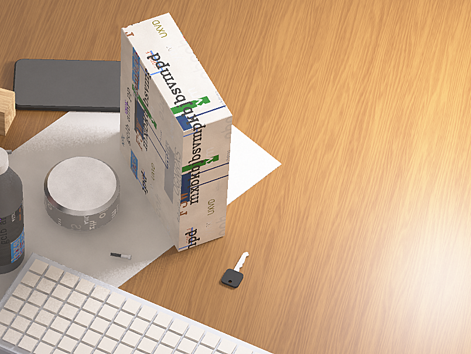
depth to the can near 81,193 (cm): 285
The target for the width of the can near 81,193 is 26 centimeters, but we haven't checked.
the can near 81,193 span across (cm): 8
